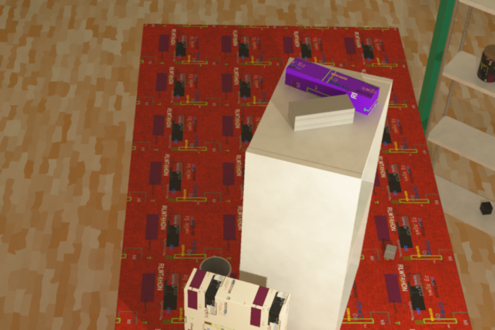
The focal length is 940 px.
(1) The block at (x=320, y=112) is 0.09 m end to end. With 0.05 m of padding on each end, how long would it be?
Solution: 0.19 m
